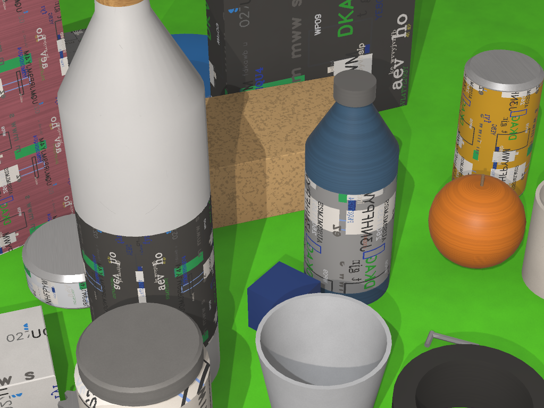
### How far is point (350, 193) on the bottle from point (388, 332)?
4.6 inches

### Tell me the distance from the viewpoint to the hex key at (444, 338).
30.9 inches

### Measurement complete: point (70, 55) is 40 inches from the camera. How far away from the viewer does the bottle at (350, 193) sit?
30 inches

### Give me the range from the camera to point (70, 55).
40 inches

